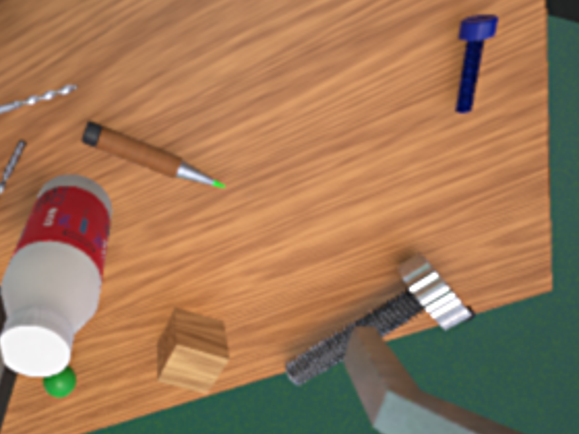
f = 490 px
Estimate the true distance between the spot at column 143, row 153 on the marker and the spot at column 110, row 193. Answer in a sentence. As the crow flies, the spot at column 143, row 153 on the marker to the spot at column 110, row 193 is 39 mm.
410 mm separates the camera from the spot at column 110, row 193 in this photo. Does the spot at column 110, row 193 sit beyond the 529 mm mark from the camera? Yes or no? no
